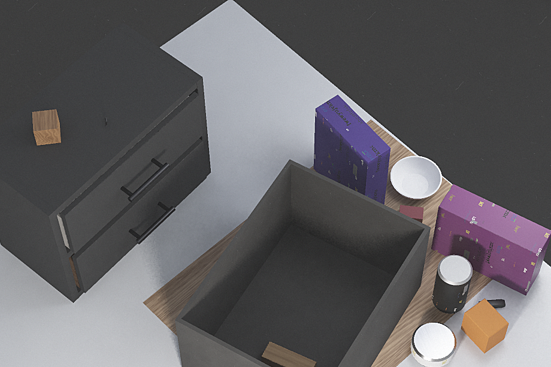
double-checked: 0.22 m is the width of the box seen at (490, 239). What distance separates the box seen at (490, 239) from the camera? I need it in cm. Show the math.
Physical size = 22.0 cm (your figure)
Endpoints: (437, 213), (541, 264)
Size in the image = √((541 − 437)² + (264 − 213)²) = 116 px
Focal length ≈ 1340 px
Depth = focal length × physical size / size in the image = 1340 × 22.0 / 116 = 254.1 cm
